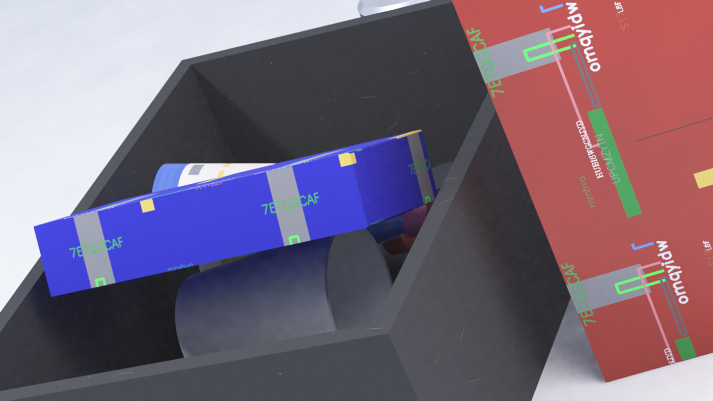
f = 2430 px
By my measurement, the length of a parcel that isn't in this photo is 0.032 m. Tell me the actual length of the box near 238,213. 0.21 m
